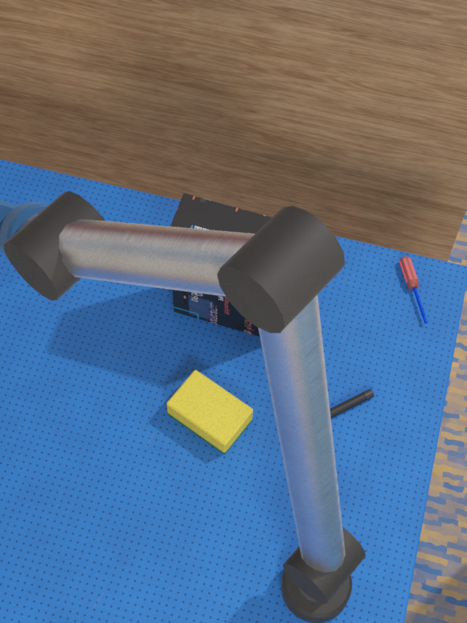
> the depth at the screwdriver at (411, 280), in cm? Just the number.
158.4
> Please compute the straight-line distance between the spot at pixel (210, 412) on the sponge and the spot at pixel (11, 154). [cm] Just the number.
105.5
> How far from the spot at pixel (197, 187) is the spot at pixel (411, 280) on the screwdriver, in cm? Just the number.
75.1
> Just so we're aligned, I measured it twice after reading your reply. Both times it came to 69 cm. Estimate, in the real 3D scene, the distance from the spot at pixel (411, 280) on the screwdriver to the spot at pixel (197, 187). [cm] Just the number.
69
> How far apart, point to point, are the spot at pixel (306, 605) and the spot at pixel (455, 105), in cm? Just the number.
82.5
